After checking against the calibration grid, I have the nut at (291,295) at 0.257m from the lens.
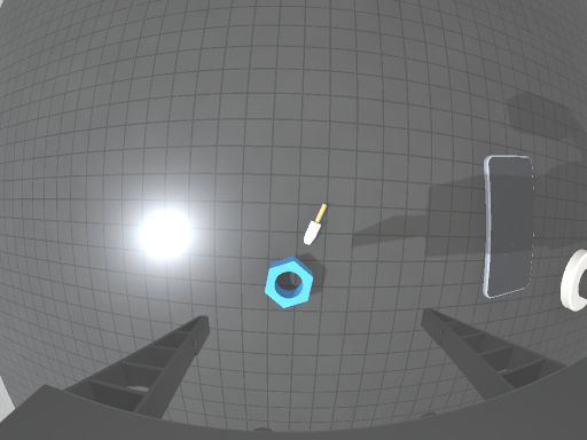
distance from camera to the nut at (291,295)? 0.257m
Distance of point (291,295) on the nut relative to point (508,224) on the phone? 0.25m
